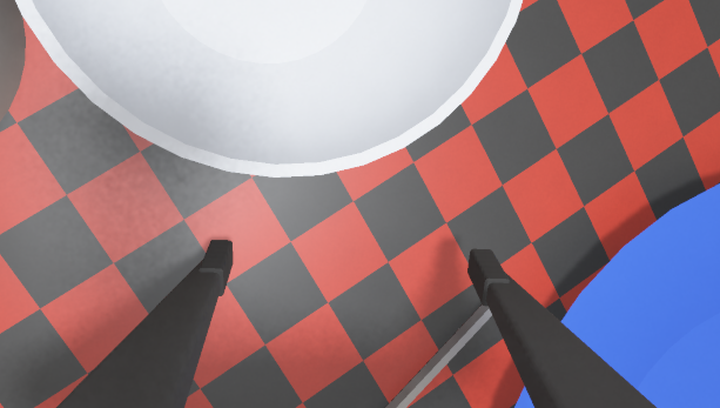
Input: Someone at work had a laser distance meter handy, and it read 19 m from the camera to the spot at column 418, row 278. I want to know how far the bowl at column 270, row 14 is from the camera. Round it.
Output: 16 cm
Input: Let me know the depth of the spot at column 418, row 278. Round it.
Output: About 19 cm, going by the photo. Is 19 m a typo?
